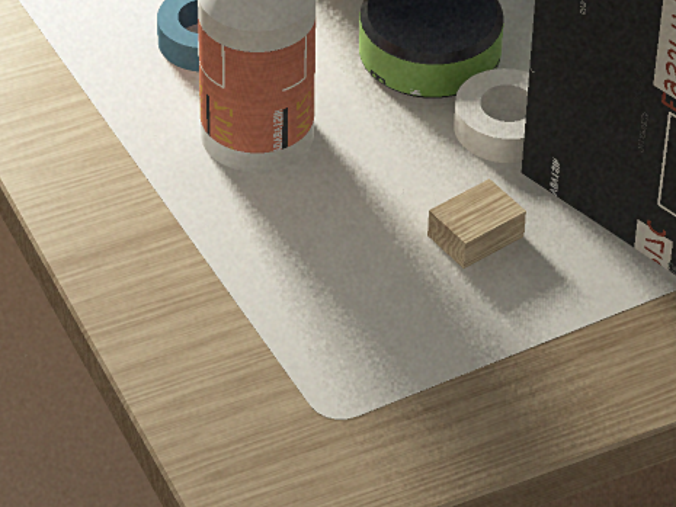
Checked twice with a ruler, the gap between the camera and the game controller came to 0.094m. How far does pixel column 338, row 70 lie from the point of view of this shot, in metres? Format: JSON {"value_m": 1.84}
